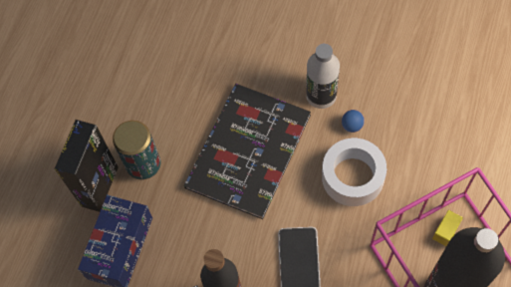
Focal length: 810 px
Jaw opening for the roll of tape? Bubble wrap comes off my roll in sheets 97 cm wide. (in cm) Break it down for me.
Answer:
Depth ~ 145.5 cm
Edges: (322, 172), (385, 172)
Span in the image = 385 - 322 = 63 px
Physical span = depth * span in the image / focal length = 145.5 * 63 / 810 = 11.3 cm
